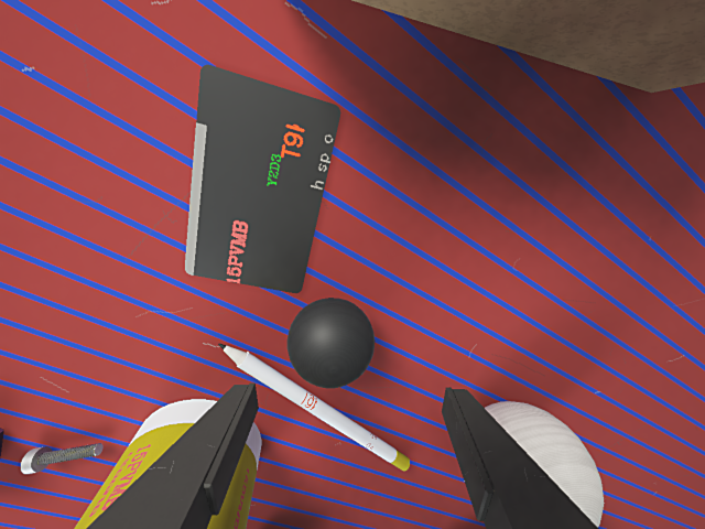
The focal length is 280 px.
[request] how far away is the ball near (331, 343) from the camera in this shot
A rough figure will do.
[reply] ~11 cm
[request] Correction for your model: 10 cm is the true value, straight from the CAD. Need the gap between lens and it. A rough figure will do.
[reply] 10 cm
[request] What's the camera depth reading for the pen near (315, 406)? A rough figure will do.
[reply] ~14 cm
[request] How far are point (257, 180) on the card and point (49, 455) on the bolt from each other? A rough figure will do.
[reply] ~16 cm
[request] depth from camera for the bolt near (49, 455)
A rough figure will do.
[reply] ~13 cm
